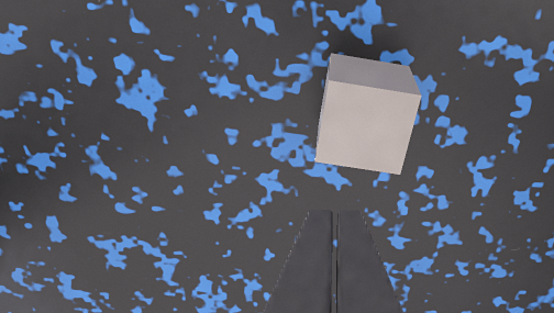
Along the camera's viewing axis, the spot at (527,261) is 227 millimeters out.
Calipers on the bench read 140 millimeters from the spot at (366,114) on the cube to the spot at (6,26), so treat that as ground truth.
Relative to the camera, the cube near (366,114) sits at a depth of 154 millimeters.
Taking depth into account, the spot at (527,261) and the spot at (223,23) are 175 millimeters apart.
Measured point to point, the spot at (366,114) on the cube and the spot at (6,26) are 140 millimeters apart.
